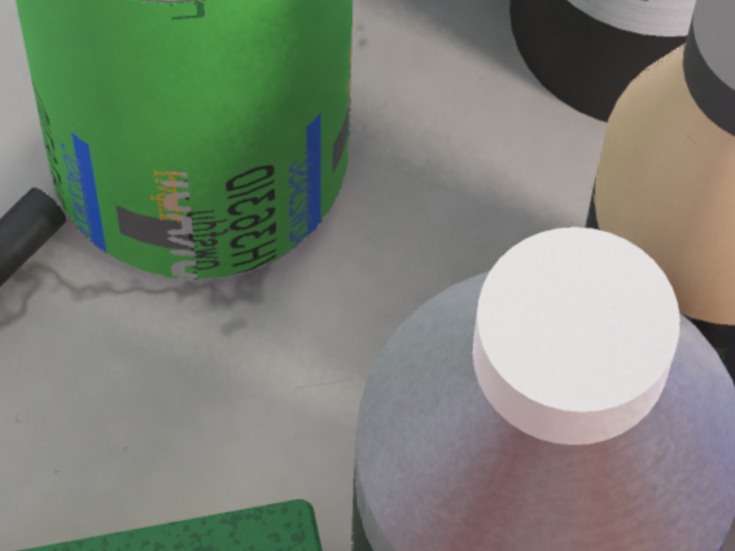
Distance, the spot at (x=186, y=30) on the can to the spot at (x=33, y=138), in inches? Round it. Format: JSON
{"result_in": 5}
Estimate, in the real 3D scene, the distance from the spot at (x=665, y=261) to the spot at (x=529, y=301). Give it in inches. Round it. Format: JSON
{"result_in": 3}
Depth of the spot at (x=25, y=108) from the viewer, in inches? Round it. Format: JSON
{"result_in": 23}
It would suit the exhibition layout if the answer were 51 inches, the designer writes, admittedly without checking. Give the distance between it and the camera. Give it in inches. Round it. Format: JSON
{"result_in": 23}
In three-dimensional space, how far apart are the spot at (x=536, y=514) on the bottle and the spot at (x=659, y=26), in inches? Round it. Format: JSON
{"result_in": 7}
